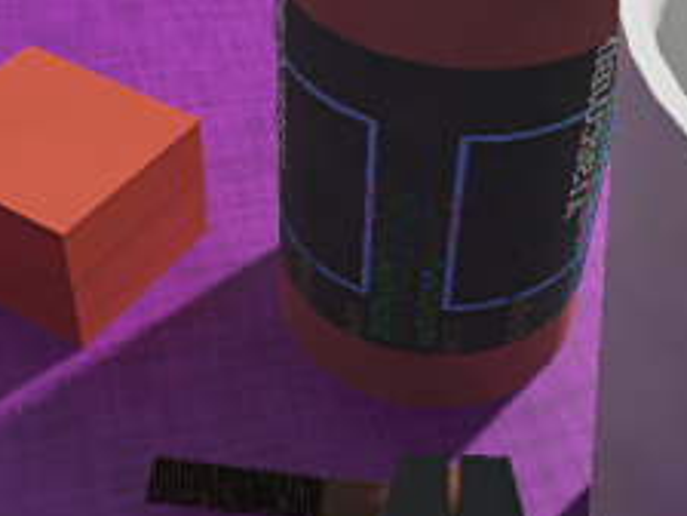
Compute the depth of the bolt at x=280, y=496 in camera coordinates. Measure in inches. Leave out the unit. 7.7
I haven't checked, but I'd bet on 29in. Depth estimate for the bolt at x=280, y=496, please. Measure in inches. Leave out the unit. 7.7
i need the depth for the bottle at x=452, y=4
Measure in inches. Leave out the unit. 6.2
